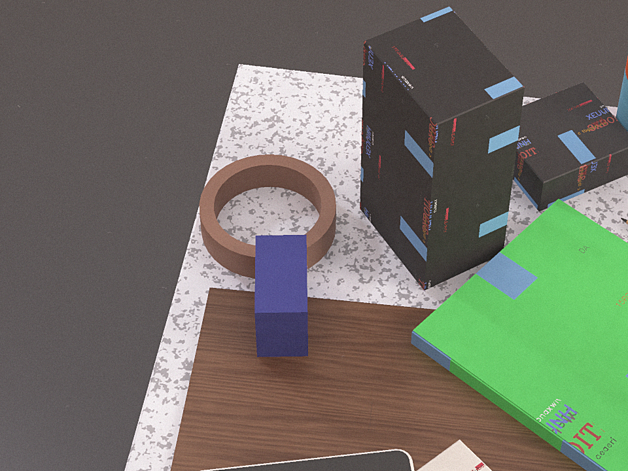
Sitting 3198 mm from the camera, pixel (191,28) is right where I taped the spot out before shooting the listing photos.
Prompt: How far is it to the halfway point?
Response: 1599 mm

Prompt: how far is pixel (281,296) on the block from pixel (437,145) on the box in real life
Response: about 199 mm

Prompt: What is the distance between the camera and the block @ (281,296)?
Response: about 1481 mm

